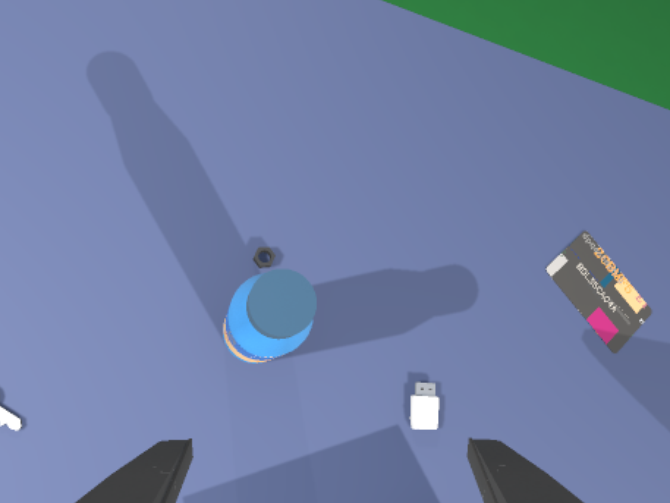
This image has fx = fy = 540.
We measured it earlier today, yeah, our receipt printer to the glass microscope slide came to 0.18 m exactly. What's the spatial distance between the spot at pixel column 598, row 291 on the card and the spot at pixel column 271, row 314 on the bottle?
0.304 m
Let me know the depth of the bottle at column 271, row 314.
0.234 m
